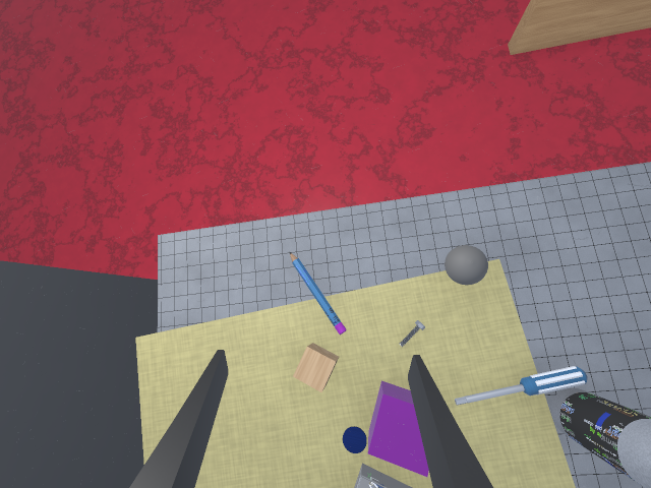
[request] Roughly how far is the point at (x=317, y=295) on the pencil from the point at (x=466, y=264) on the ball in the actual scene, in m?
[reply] Roughly 0.152 meters.
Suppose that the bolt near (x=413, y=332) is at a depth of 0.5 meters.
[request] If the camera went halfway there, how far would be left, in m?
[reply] 0.25 meters.
